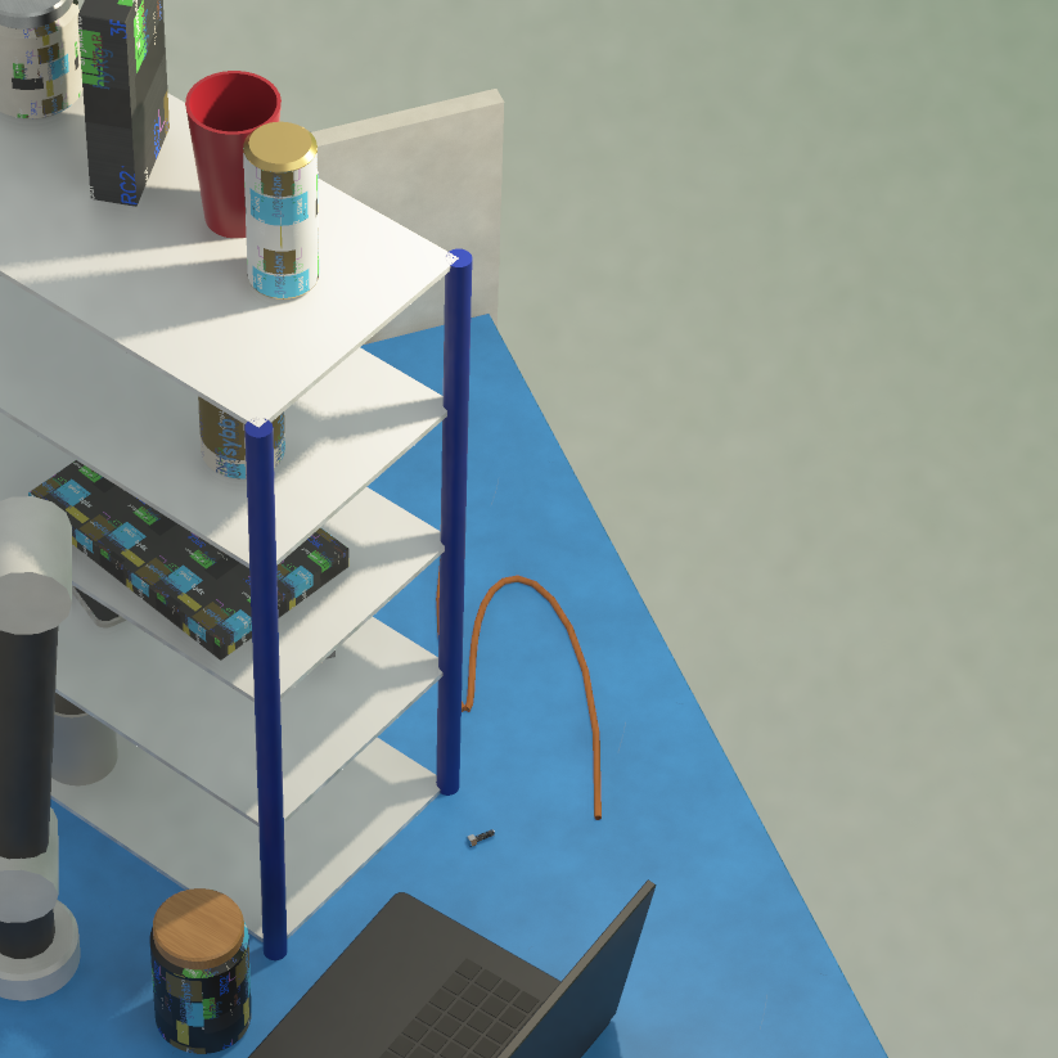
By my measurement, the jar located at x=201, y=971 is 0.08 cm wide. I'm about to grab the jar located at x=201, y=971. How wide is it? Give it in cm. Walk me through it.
0.08 cm can't be right, so I'll go by the picture.
Depth ≈ 318.7 cm
Edges: (152, 973), (248, 969)
Apparent size = √((248 − 152)² + (973 − 969)²) = 96 px
Focal length ≈ 4000 px
Real size = depth × apparent size ÷ focal length = 318.7 × 96 ÷ 4000 = 7.6 cm
